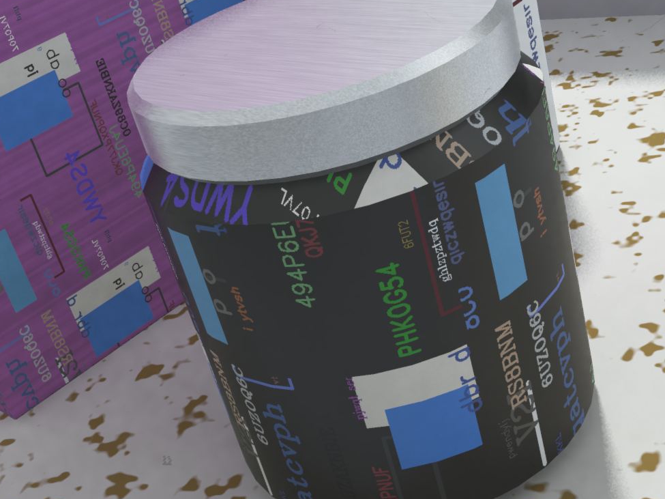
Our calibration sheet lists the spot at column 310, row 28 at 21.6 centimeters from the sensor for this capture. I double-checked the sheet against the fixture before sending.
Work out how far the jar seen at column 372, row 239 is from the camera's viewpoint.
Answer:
19 centimeters
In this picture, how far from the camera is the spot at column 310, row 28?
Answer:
21.6 centimeters
